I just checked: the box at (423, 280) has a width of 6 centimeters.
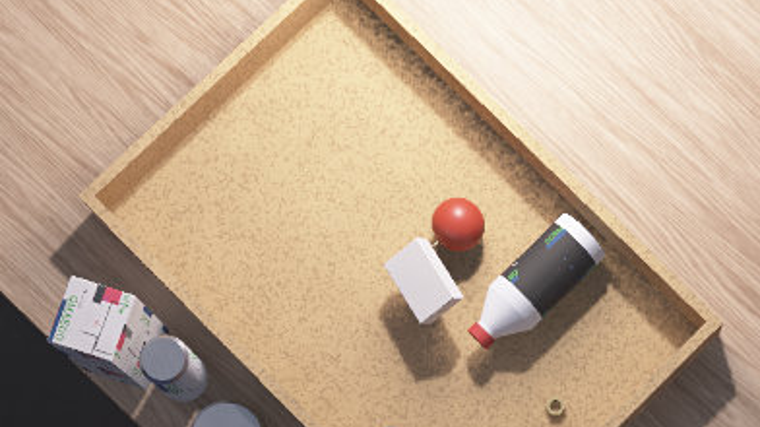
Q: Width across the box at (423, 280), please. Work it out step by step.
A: Actual span = 6.0 cm, as given
There's nothing to calculate: the width is 6.0 cm.
